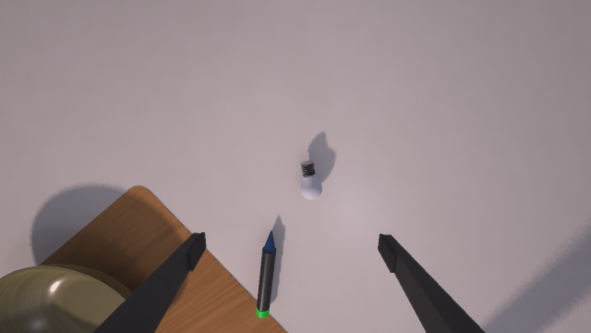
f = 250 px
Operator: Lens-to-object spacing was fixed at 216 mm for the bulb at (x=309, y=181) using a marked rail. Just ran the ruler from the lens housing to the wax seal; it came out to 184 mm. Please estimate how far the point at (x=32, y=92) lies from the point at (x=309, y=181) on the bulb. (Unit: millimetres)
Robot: 254 mm.
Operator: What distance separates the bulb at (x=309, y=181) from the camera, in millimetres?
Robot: 216 mm.
